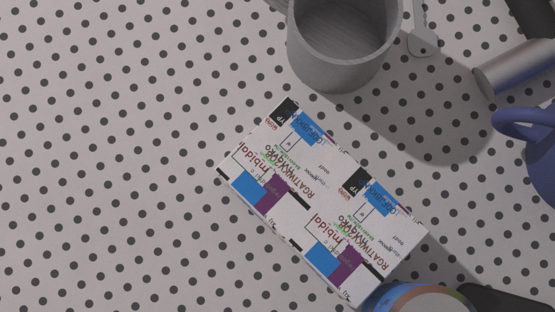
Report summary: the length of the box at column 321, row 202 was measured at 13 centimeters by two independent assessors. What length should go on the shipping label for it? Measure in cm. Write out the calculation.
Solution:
Physical span ~ 13.0 cm, as given
No estimate is needed, so the answer is 13.0 cm.
